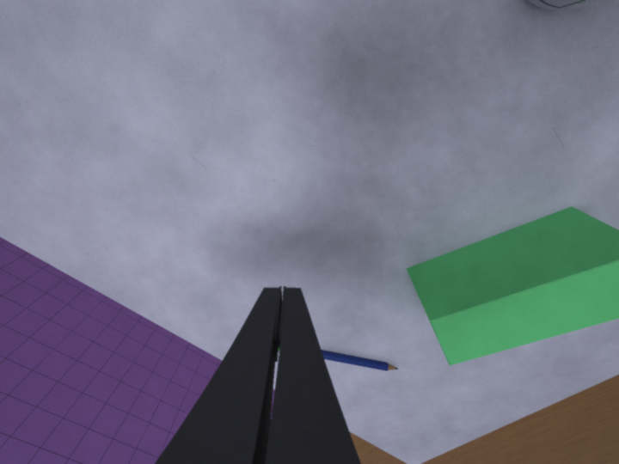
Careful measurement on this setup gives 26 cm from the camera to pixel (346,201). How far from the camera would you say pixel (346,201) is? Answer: 26 cm
